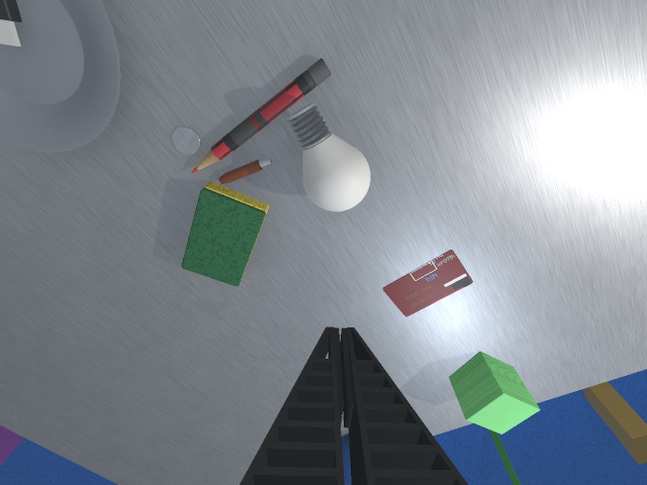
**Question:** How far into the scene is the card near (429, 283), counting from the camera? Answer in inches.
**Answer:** 13.3 in.

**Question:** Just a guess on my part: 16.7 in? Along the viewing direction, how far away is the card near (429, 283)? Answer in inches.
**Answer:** 13.3 in.

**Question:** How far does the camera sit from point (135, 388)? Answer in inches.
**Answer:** 17.1 in.

